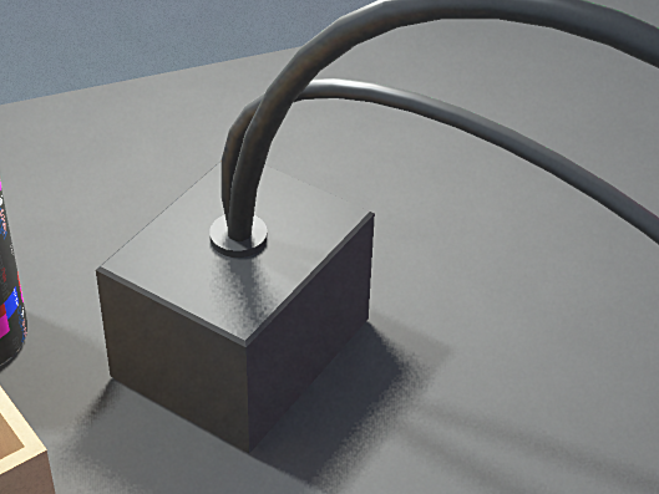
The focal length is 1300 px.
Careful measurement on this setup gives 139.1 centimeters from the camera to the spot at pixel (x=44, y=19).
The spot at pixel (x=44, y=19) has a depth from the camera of 139.1 centimeters.
